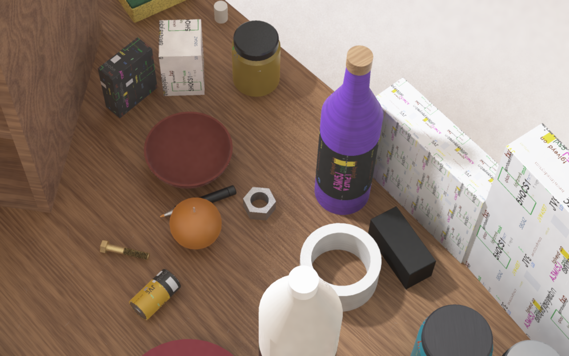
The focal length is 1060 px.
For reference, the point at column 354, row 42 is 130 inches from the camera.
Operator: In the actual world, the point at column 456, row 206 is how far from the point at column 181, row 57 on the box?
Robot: around 23.1 inches
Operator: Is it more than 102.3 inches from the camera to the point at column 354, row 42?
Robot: yes
